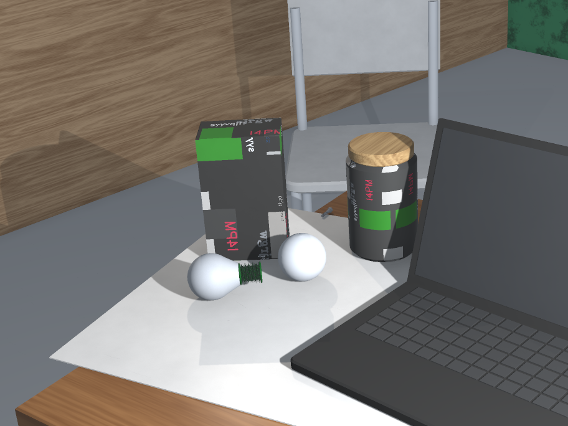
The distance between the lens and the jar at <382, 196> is 1.176m.
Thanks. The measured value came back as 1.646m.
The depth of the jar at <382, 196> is 1.646m.
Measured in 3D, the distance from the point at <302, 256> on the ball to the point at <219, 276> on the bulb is 0.137m.
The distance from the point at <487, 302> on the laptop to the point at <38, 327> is 2.92m.
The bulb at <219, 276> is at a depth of 1.588m.
